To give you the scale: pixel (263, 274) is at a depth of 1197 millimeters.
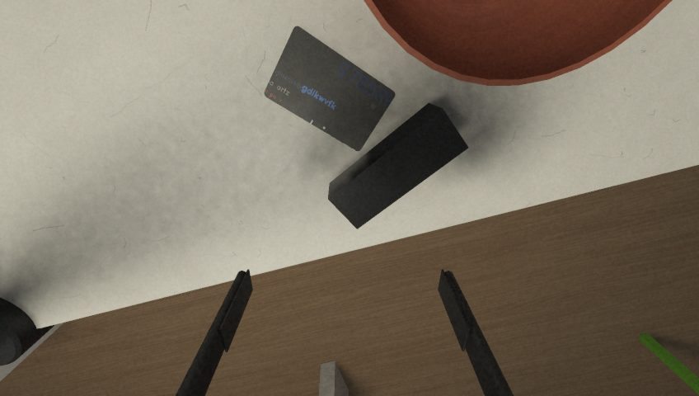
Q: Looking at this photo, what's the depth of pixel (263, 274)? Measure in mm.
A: No need to estimate: it's 1197 millimeters.
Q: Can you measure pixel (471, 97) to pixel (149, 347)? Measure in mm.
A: 1758 millimeters
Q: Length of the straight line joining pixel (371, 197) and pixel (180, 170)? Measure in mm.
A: I get 135 millimeters.
